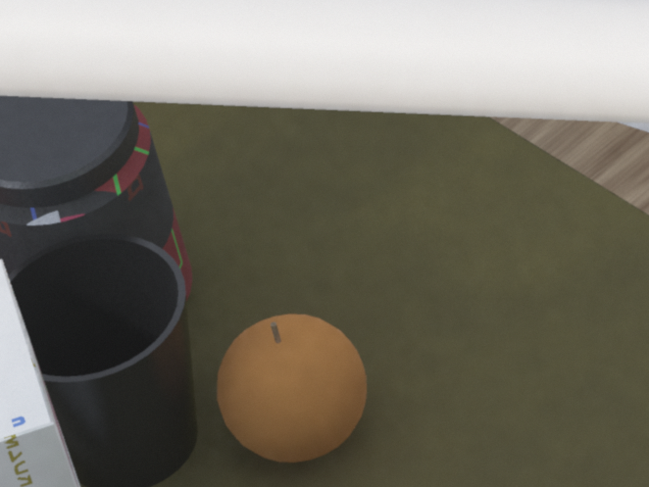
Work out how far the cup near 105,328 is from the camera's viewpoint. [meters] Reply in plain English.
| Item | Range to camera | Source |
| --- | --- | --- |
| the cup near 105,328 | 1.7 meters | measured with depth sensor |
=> That's 1.7 meters.
